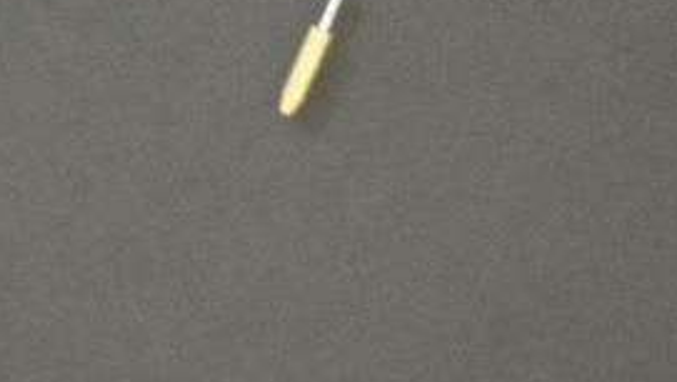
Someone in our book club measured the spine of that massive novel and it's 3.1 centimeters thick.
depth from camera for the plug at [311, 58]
The camera is 37.7 centimeters from the plug at [311, 58].
